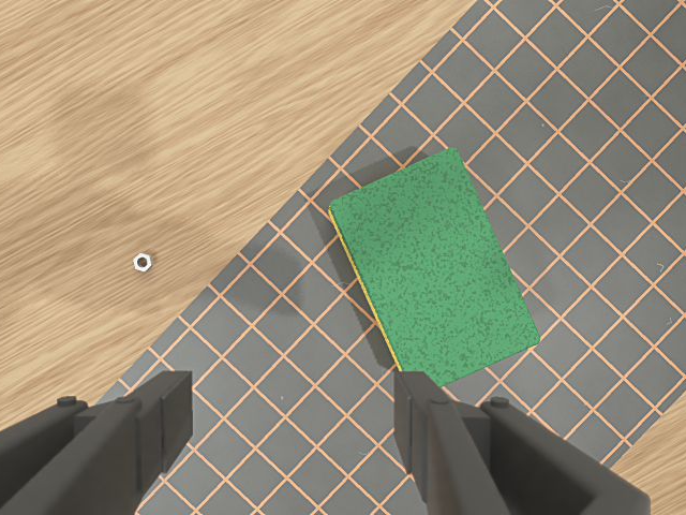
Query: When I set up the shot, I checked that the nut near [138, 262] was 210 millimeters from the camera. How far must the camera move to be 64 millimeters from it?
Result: That would be 146 millimeters.
